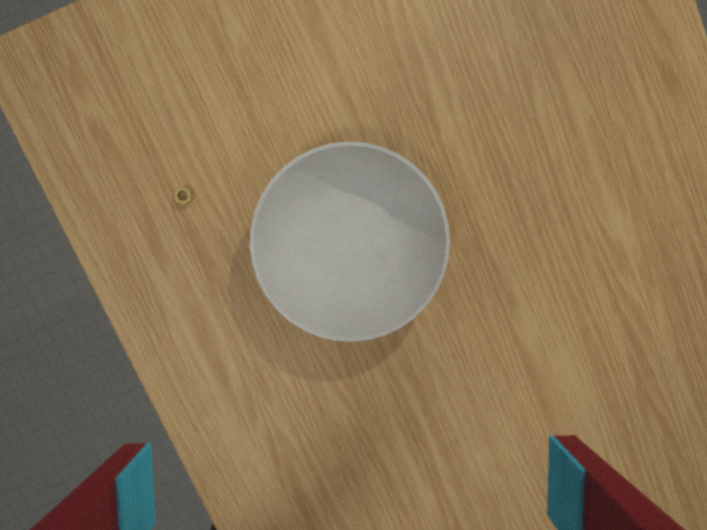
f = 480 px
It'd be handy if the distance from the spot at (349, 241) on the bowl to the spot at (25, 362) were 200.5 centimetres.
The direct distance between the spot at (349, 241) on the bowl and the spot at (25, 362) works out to 124.7 centimetres.
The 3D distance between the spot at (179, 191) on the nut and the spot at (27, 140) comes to 12.8 centimetres.
